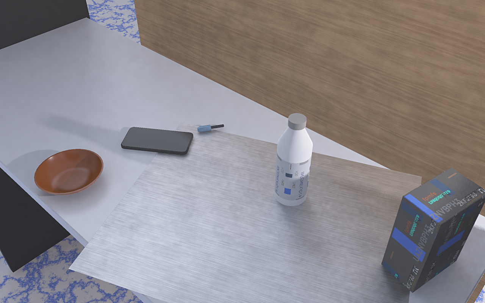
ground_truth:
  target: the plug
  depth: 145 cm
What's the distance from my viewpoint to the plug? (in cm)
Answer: 145 cm
